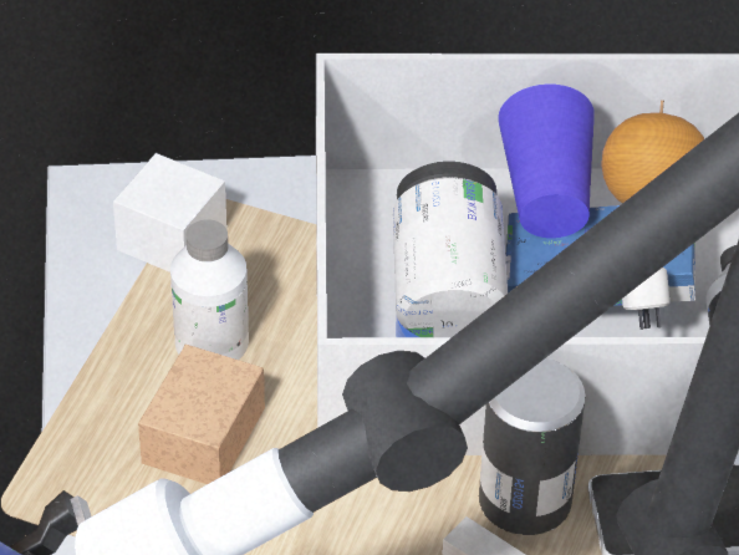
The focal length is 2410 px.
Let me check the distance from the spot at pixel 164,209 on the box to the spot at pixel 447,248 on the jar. roughly 0.24 m
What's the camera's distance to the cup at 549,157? roughly 1.78 m
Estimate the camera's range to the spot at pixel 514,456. roughly 1.62 m
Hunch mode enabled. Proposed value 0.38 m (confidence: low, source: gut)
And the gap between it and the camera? roughly 1.62 m
